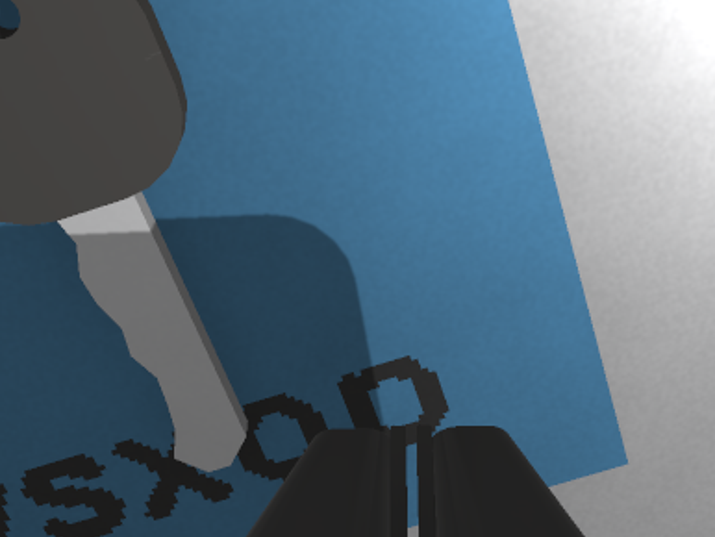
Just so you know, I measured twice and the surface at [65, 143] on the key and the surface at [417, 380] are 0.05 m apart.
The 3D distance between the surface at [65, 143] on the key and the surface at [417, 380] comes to 0.05 m.
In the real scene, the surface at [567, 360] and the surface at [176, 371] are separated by 0.05 m, point to point.
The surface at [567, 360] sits 0.13 m from the camera.
